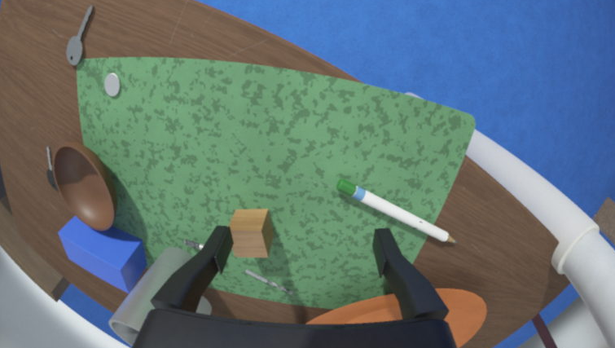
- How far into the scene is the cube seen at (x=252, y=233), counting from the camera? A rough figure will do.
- Approximately 18 cm.
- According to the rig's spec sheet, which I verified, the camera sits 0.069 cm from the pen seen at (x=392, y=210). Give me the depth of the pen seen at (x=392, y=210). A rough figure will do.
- That 0.069 cm doesn't fit this picture. I'd estimate 19 cm.
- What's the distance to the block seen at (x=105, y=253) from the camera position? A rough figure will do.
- I'd estimate 20 cm.
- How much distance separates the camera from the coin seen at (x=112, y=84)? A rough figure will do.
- It's 16 cm away.
